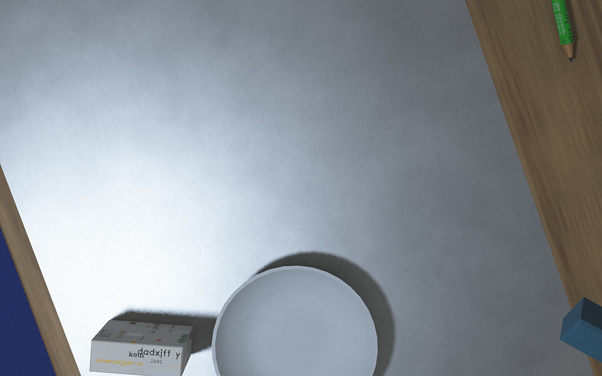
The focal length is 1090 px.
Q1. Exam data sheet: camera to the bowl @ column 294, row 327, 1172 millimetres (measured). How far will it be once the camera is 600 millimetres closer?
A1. 572 millimetres

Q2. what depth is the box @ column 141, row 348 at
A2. Approx. 1074 millimetres

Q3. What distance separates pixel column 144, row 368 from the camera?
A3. Approx. 1075 millimetres

